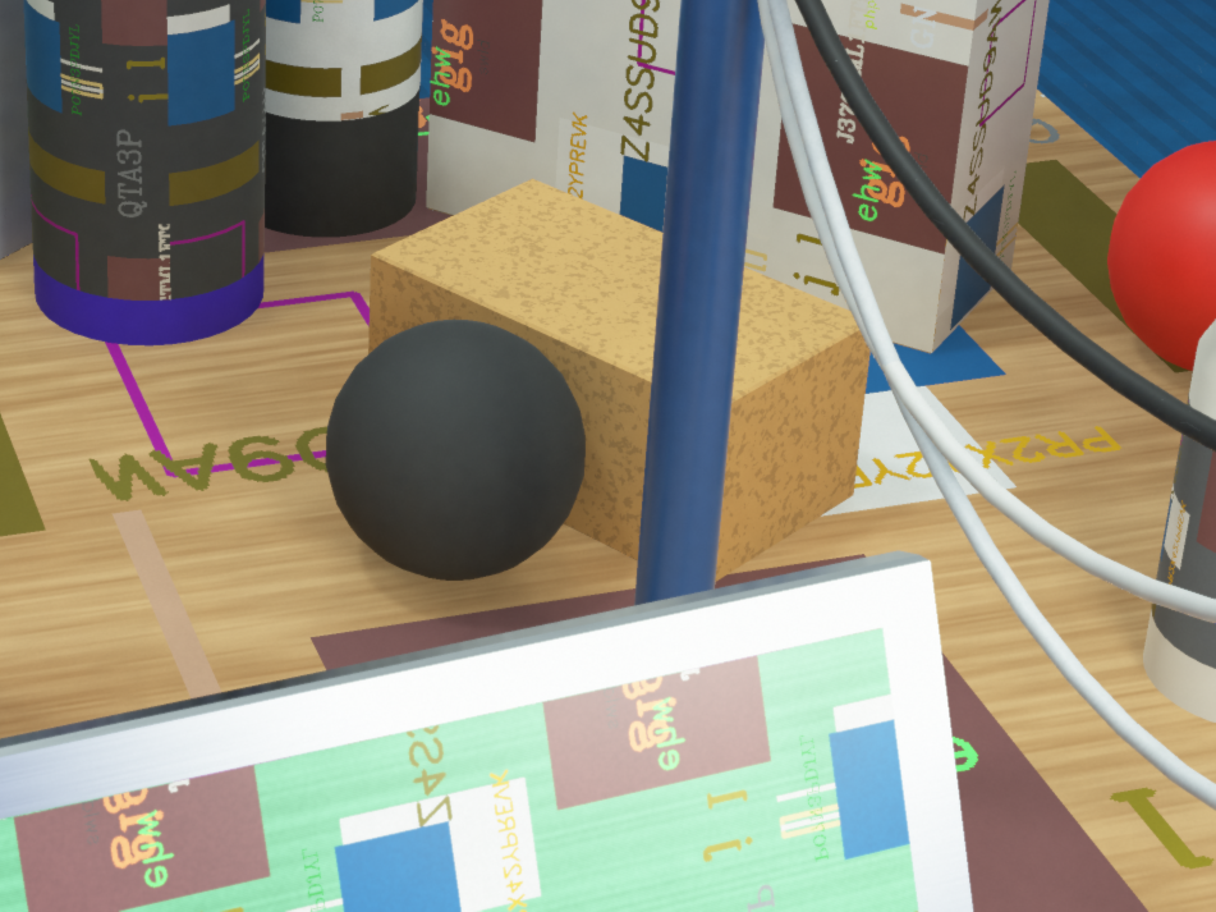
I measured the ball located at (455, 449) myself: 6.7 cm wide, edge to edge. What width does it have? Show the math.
True span ≈ 6.7 cm (given)
There's nothing to calculate: the width is 6.7 cm.
